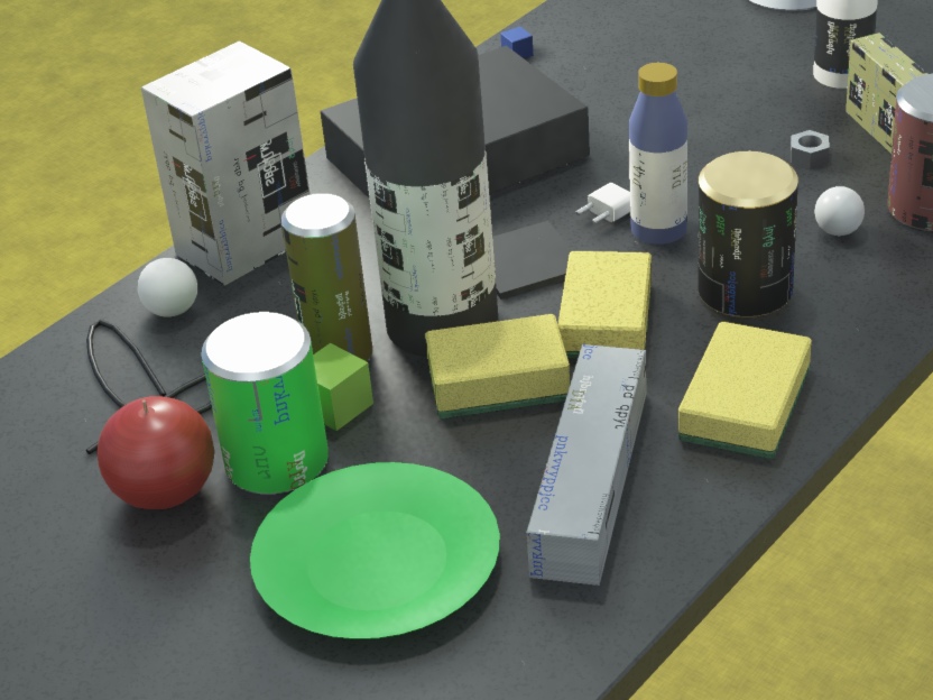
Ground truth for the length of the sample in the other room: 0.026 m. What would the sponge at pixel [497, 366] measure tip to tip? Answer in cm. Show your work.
Distance: about 133.2 cm
Edges: (431, 375), (565, 356)
Size in pixels = sqrt((565 - 431)^2 + (375 - 356)^2) = 135 px
Focal length: about 1840 px
Real size = distance * size in pixels / focal length = 133.2 * 135 / 1840 = 9.8 cm
